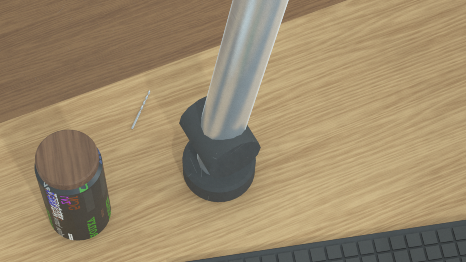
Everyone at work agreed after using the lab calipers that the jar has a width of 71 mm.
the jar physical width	71 mm
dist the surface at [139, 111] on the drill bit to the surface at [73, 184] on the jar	229 mm
